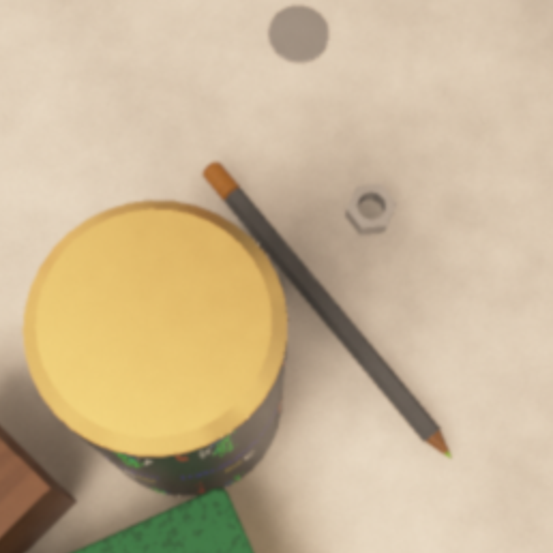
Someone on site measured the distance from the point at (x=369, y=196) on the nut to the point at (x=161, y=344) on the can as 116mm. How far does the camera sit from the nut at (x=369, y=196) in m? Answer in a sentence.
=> The camera is 0.301 m from the nut at (x=369, y=196).
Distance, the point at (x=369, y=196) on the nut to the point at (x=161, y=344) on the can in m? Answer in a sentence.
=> I get 0.116 m.
